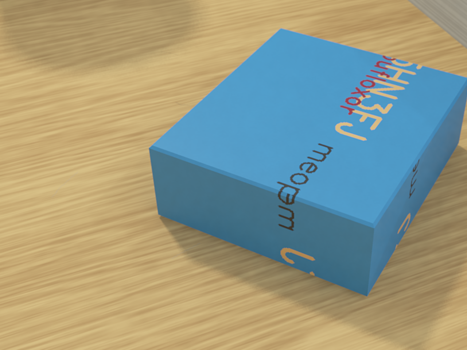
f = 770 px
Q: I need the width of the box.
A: 0.081 m
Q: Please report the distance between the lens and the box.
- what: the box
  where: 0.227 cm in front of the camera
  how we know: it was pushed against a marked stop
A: Roughly 0.227 m. The 0.227 cm figure must have the wrong number or unit.
